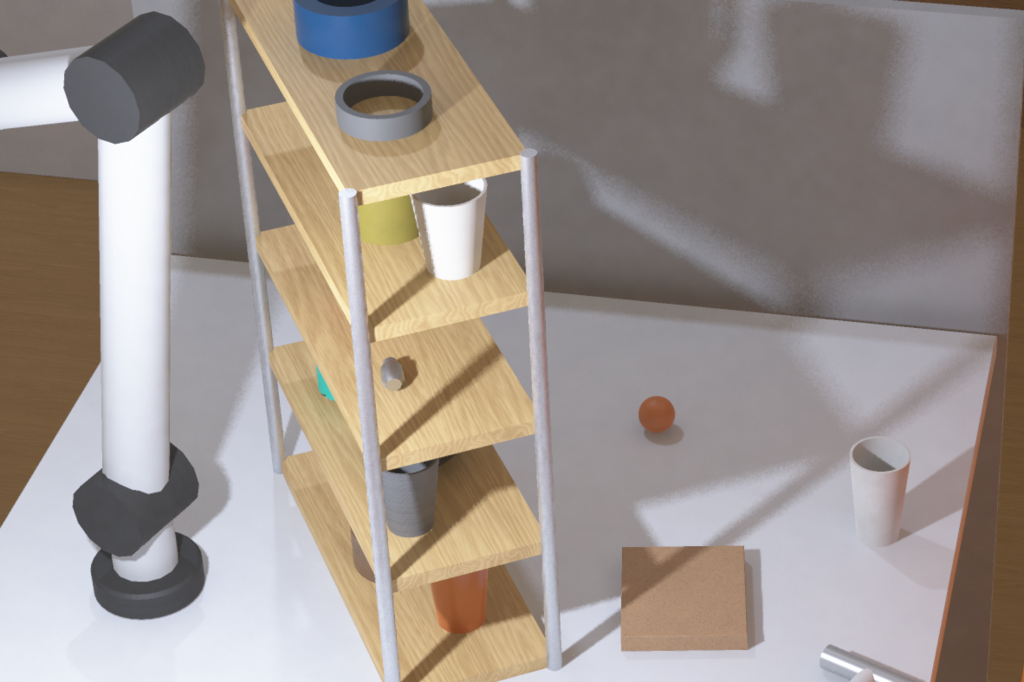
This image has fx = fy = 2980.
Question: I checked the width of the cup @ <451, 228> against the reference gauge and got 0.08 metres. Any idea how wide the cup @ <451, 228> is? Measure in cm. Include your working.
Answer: True size = 8.0 cm (given)
Answer: 8.0 cm
